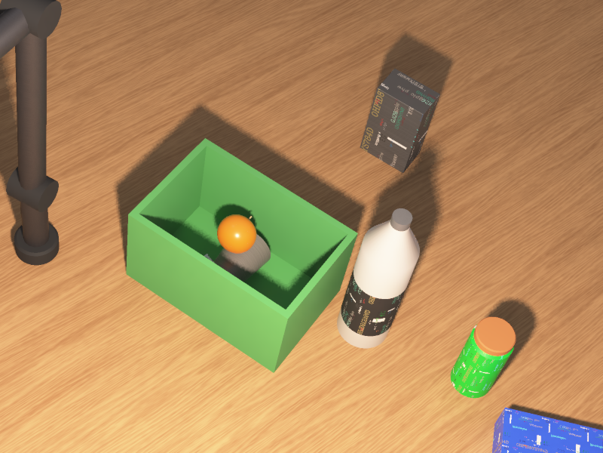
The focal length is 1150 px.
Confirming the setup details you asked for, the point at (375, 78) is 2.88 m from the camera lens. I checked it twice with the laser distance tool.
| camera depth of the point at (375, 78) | 2.88 m |
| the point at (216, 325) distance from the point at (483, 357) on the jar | 0.55 m |
